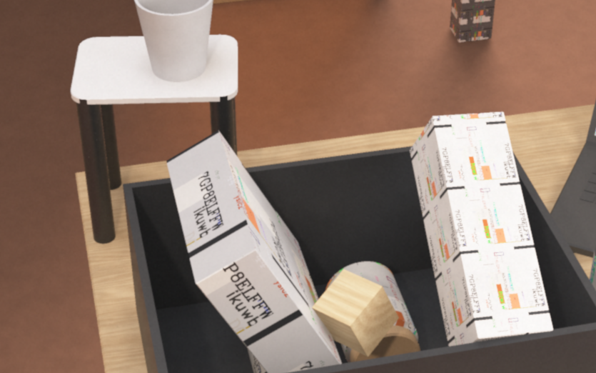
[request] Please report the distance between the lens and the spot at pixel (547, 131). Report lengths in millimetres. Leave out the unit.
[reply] 1664
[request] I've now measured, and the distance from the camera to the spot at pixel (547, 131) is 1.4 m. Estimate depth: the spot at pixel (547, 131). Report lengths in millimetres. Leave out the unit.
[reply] 1400
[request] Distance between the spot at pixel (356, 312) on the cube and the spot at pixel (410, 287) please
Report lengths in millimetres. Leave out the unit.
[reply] 223
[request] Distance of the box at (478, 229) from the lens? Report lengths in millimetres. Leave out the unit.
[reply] 967
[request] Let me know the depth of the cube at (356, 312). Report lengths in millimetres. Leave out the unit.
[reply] 981
